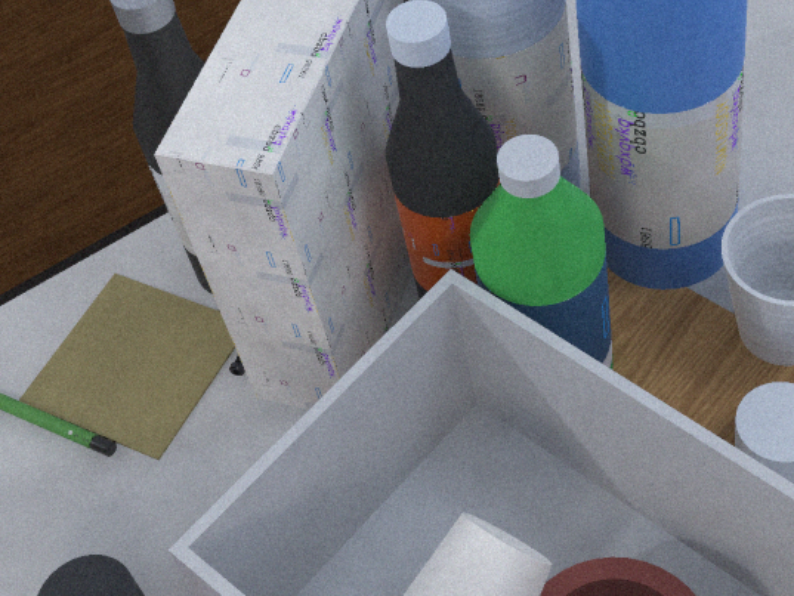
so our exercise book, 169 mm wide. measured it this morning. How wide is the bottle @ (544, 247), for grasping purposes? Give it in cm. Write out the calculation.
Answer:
Depth ~ 75.4 cm
Endpoints: (473, 258), (606, 249)
Span in pixels = sqrt((606 - 473)**2 + (258 - 249)**2) = 133 px
Focal length ~ 1480 px
True span = depth * span in pixels / focal length = 75.4 * 133 / 1480 = 6.8 cm
